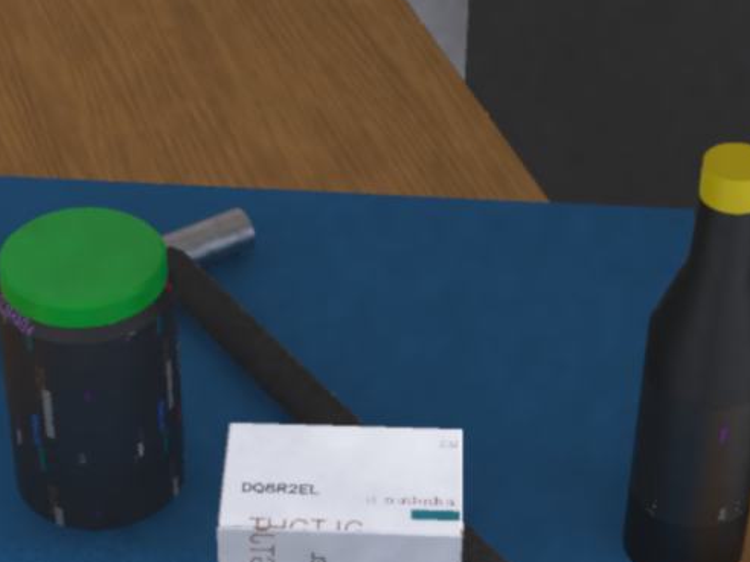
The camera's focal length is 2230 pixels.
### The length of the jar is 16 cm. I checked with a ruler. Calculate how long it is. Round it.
16 cm.

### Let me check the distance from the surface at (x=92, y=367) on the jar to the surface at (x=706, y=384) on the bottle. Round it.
About 28 cm.

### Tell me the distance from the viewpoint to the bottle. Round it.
About 100 cm.

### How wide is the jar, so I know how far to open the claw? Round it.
About 8 cm.

